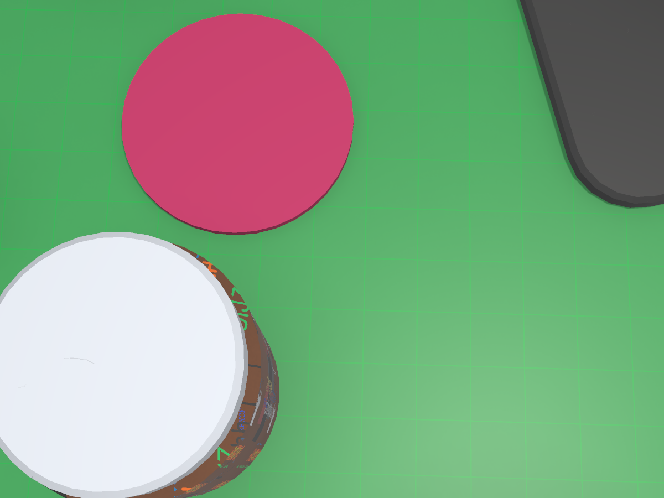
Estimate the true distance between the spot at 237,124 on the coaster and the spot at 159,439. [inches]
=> Approximately 6.4 inches
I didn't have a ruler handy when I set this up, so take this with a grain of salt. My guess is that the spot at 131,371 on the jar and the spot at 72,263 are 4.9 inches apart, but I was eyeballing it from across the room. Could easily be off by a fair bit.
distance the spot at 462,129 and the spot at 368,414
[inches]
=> Approximately 4.6 inches
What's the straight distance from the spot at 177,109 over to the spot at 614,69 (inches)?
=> Approximately 6.7 inches
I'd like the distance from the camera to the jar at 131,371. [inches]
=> Approximately 9.5 inches
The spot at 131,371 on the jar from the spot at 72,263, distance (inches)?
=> Approximately 1.3 inches
